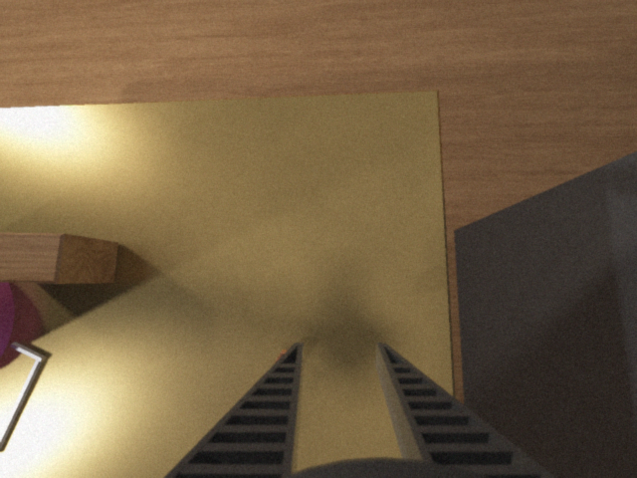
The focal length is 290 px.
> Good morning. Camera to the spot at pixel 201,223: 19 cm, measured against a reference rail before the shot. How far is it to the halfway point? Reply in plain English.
Going by the figure you gave, it's 9.5 cm.
